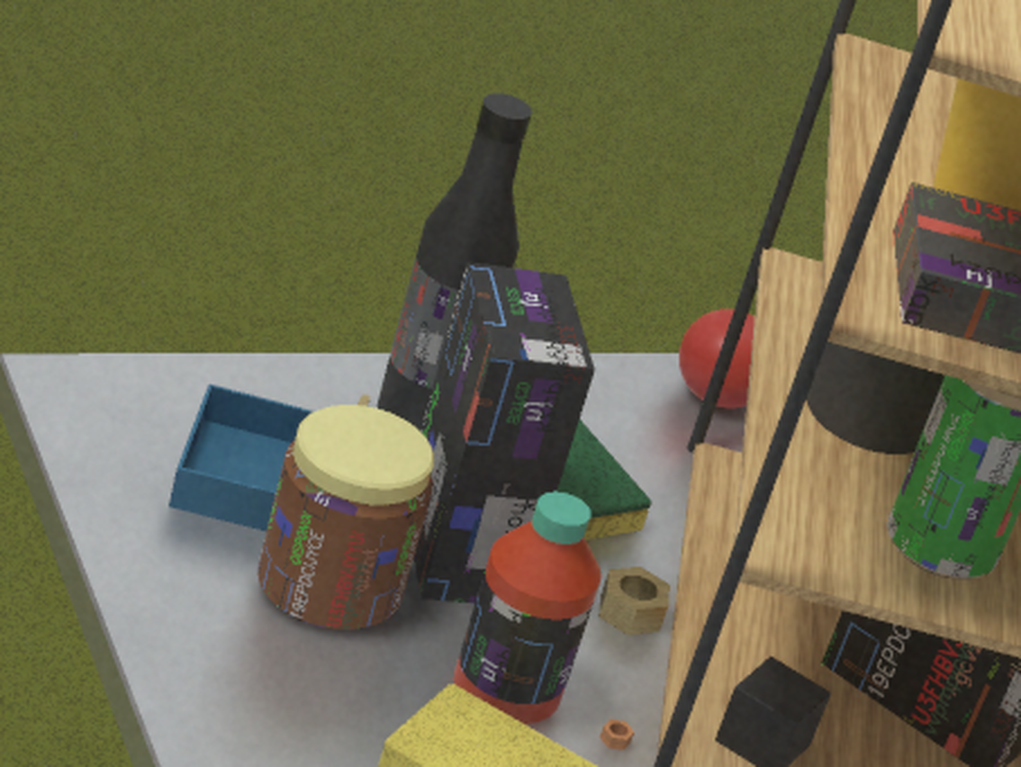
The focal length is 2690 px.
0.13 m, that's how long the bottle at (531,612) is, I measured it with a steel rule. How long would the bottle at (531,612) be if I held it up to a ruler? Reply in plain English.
Based on your figure, 0.13 m.
